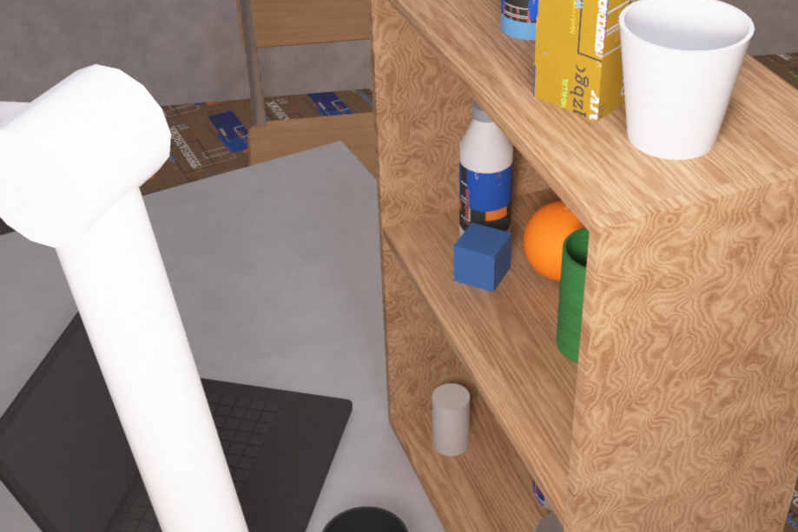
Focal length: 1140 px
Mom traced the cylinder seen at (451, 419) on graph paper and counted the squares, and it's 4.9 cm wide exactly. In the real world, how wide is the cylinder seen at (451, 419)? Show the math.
Actual span = 4.9 cm (given)
So the width is 4.9 cm.
